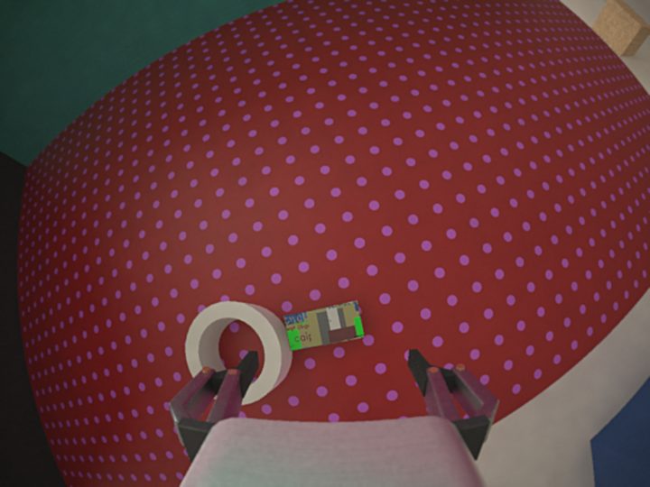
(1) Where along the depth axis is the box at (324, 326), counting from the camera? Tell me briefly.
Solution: Estimated at 29 cm.
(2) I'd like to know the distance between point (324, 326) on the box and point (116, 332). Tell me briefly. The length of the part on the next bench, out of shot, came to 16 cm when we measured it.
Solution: Around 32 cm, point to point.
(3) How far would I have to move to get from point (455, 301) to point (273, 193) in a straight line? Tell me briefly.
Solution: Close to 26 cm.
